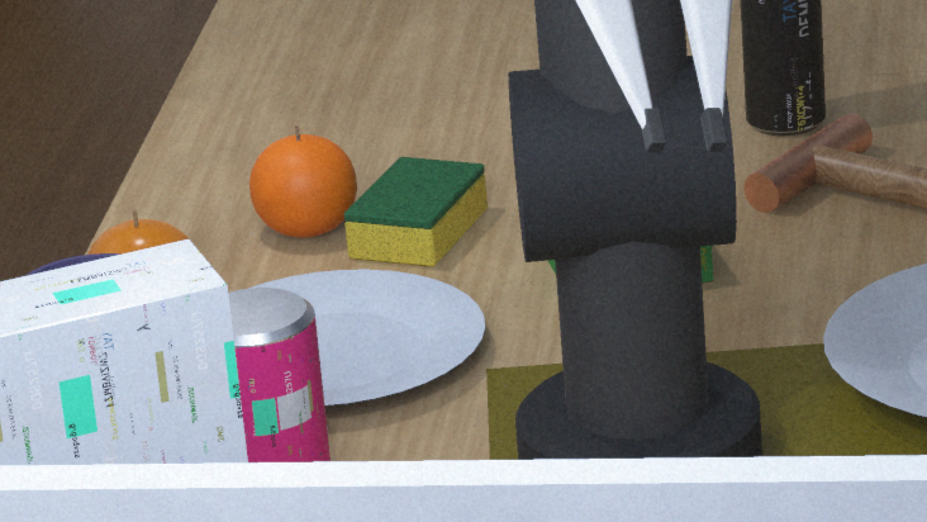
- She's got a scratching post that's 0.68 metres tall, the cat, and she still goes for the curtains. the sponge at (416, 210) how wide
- About 0.08 metres.
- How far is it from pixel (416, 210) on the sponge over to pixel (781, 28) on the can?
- About 0.29 metres.
